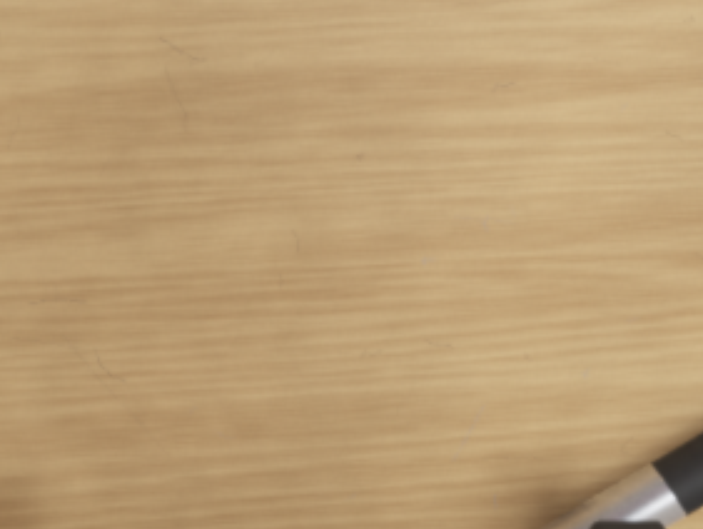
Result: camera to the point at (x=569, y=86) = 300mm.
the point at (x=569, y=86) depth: 300mm
